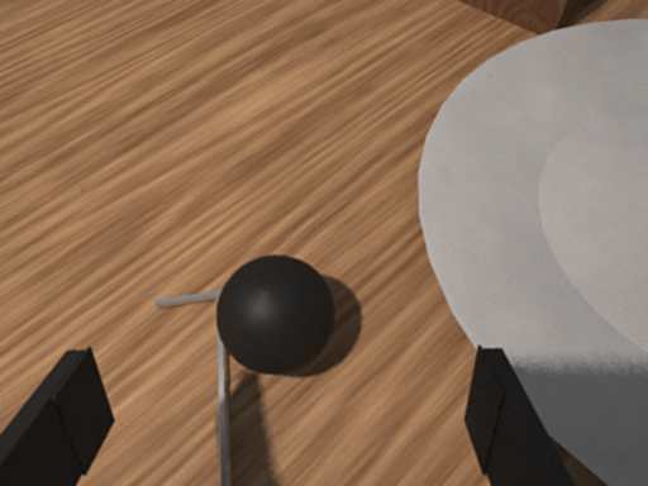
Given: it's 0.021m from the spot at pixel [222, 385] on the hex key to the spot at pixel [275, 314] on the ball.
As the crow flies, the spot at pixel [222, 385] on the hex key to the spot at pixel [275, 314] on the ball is 0.021m.
